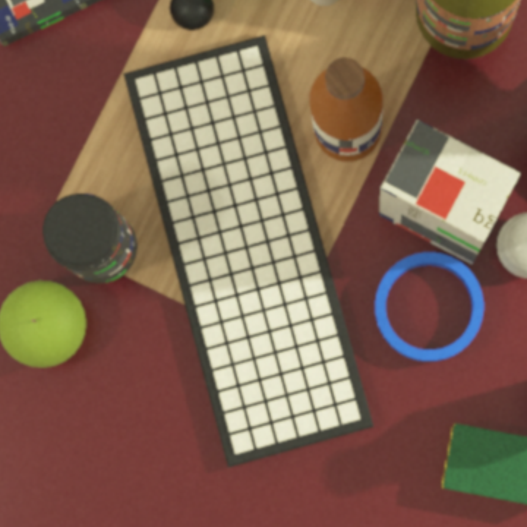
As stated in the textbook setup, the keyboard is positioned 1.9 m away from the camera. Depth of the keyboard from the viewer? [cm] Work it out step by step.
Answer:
Depth = 190.0 cm (as stated)
So the depth is 190.0 cm.
